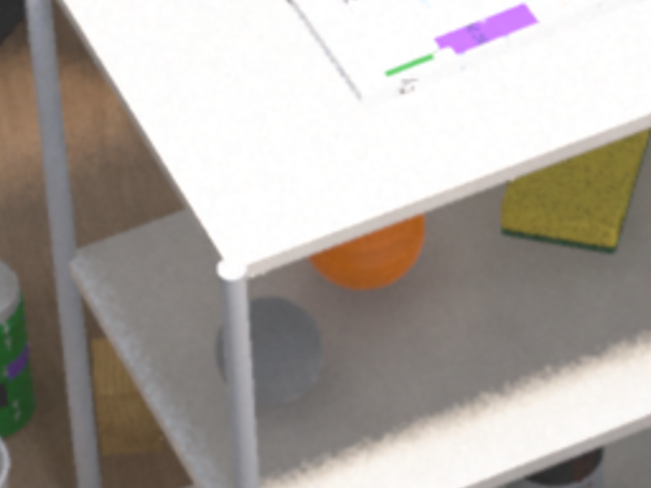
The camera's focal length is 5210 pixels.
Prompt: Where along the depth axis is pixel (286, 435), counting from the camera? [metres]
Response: 3.18

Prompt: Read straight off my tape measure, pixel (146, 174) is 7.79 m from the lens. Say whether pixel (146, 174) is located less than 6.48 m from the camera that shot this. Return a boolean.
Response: False

